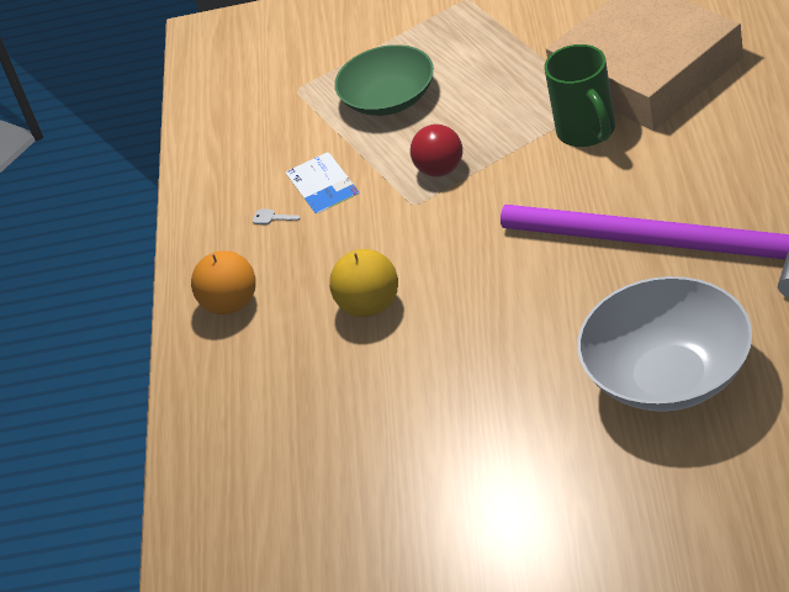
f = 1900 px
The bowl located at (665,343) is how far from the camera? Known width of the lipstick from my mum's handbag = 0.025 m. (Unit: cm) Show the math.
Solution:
Actual size: about 15.8 cm
Edges: (577, 344), (750, 344)
Size in the image = 750 - 577 = 173 px
Depth = focal length * actual size / size in the image = 1900 * 15.8 / 173 = 173.5 cm
